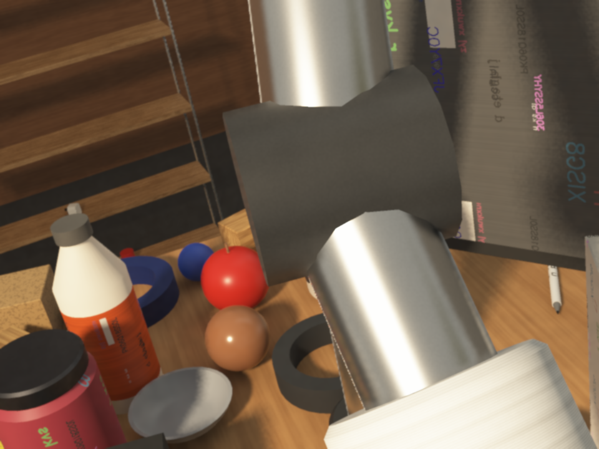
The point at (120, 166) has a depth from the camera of 359.7 cm.
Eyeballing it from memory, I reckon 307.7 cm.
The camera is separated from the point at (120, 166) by 359.7 cm.
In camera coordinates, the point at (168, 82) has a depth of 354 cm.
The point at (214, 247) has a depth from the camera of 93.9 cm.
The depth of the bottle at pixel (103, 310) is 67 cm.
